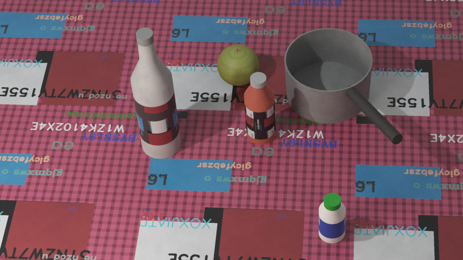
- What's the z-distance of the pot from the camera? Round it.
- Depth: 8 feet.
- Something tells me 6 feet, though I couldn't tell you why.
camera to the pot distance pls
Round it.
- Roughly 8 feet from the viewpoint.
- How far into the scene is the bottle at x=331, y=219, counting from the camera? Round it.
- It's about 7 feet away.
